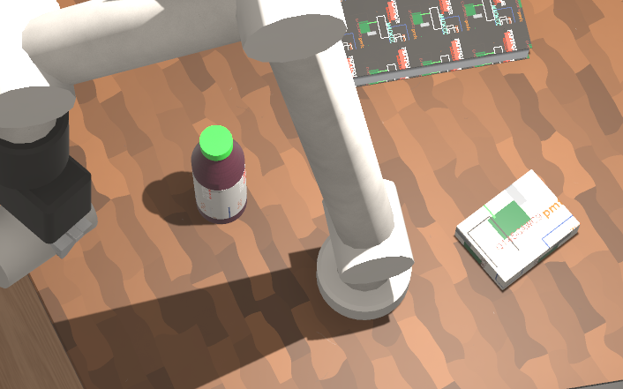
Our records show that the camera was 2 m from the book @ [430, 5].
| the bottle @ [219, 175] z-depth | 1.83 m |
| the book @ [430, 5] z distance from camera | 2 m |
